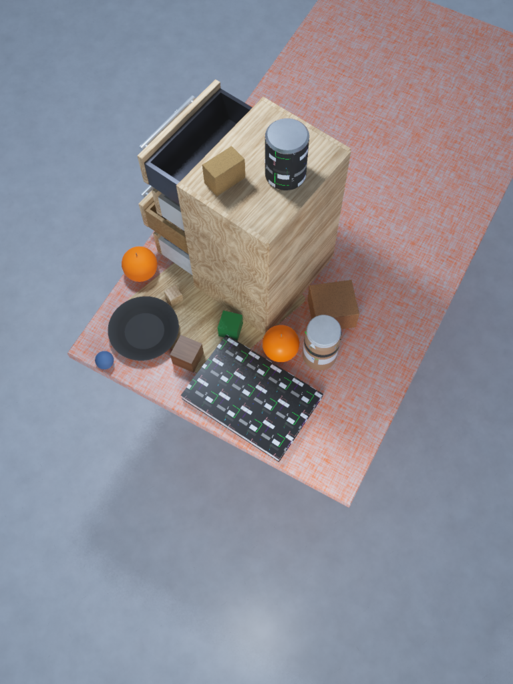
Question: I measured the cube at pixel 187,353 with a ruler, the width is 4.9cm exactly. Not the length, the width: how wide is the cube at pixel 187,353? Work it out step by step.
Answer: Real span ≈ 4.9 cm (your figure)
No estimate is needed, so the answer is 4.9 cm.
